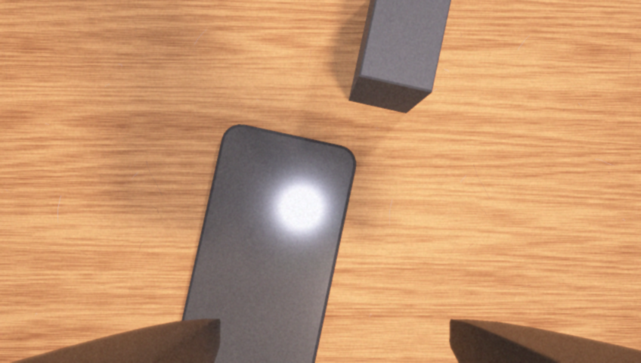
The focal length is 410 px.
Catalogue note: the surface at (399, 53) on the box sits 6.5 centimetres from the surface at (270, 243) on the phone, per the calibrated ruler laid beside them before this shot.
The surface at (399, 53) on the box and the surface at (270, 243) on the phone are 6.5 centimetres apart.
